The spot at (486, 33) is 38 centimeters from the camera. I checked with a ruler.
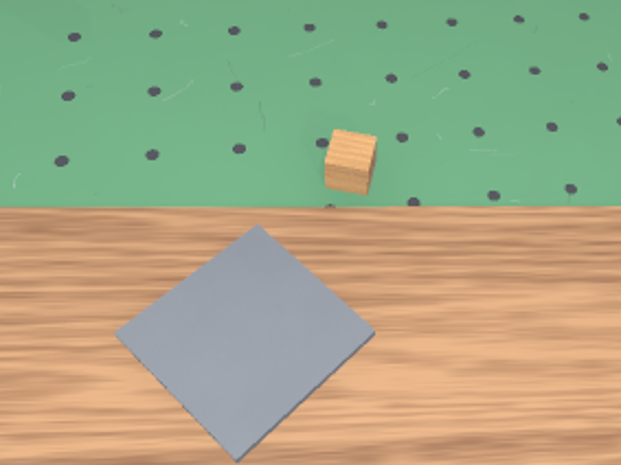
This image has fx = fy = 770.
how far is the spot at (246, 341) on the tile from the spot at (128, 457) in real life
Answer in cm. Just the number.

5.4

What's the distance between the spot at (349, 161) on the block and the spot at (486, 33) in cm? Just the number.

11.8

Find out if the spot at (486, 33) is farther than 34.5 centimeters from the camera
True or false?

true

